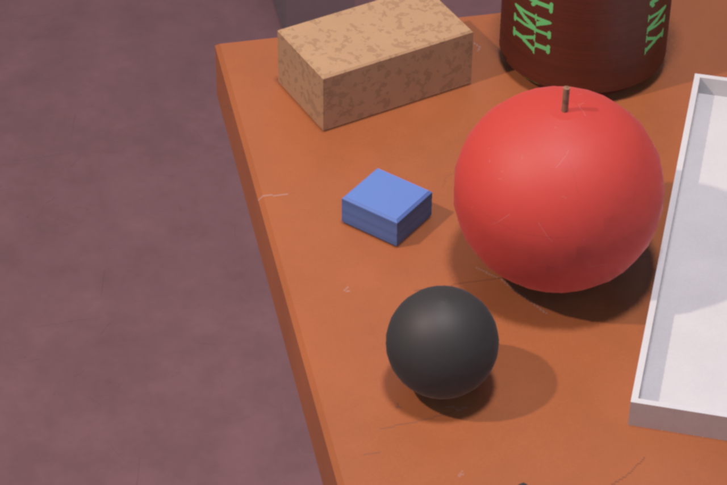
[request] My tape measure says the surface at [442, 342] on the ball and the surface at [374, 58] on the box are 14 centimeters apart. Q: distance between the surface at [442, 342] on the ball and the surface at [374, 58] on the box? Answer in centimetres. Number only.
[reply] 14
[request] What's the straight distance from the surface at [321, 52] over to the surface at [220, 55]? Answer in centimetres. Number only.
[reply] 5.1
